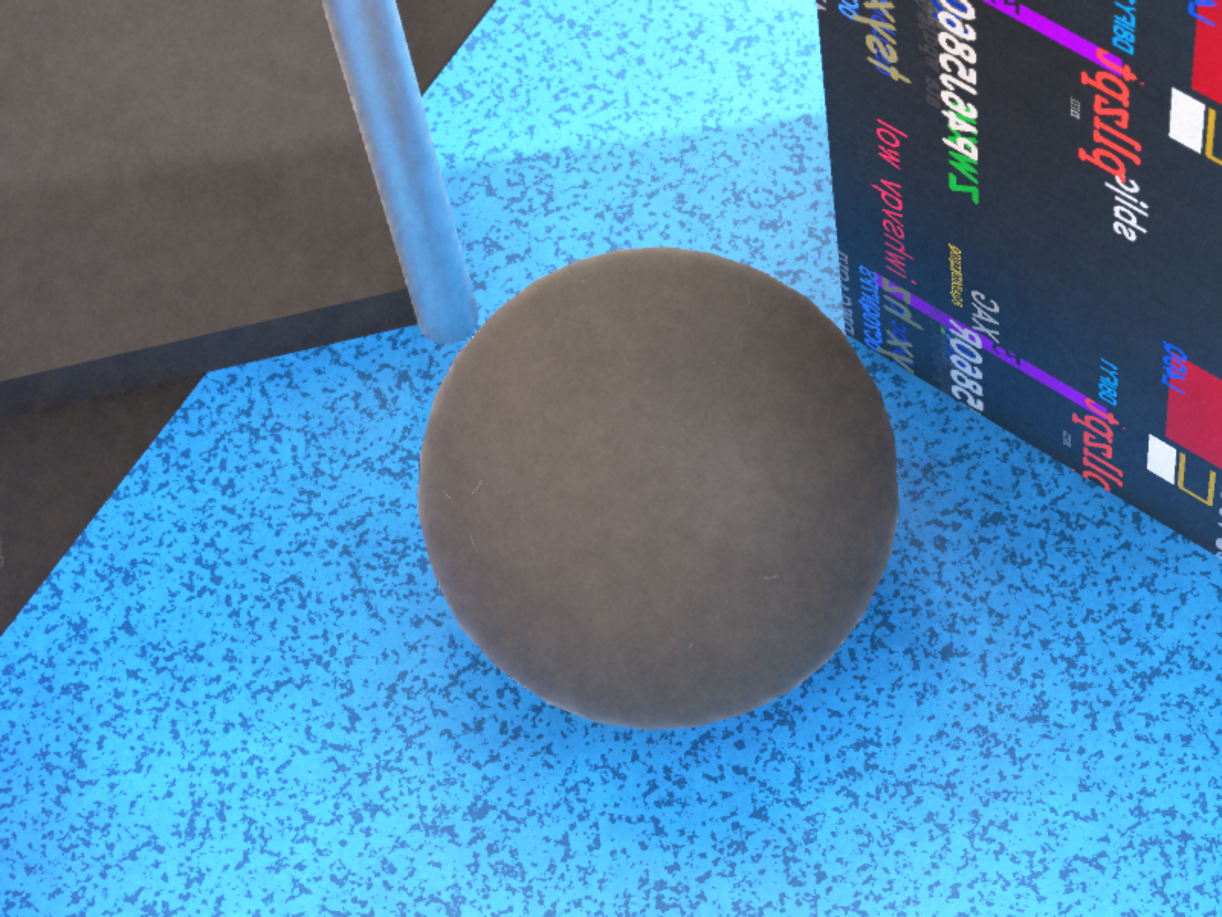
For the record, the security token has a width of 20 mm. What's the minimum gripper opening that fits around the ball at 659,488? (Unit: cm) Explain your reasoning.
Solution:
Distance ≈ 48.4 cm
Endpoints: (419, 503), (895, 473)
Span in the image = √((895 − 419)² + (503 − 473)²) = 477 px
Focal length ≈ 3570 px
True span = distance × span in the image ÷ focal length = 48.4 × 477 ÷ 3570 = 6.5 cm
